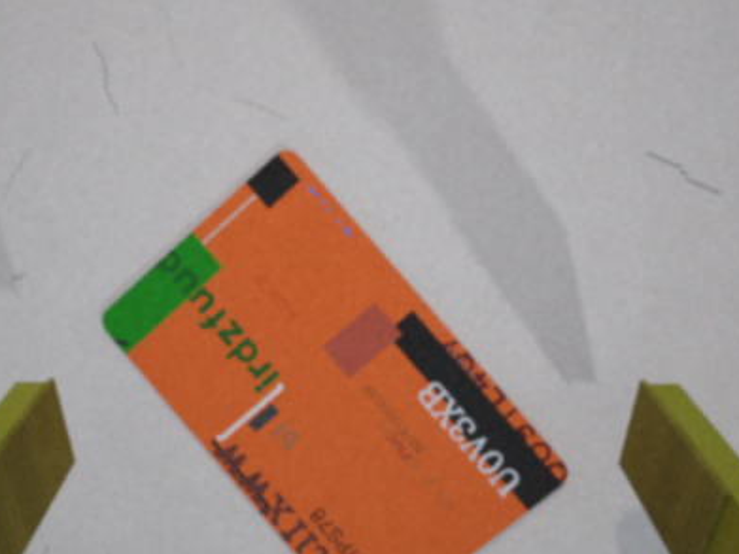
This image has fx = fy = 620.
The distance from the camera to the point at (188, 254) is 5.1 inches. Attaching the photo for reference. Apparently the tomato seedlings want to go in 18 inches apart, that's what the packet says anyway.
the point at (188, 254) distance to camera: 5.1 inches
